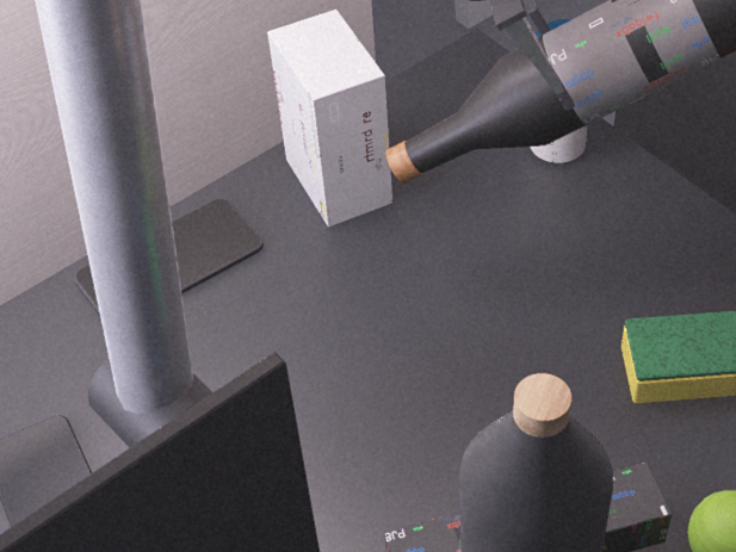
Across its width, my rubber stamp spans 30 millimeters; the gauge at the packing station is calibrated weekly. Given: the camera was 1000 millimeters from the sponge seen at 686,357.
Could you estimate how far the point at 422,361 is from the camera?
about 1057 millimeters
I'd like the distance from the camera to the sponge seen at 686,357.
1000 millimeters
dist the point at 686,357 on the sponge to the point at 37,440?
about 502 millimeters
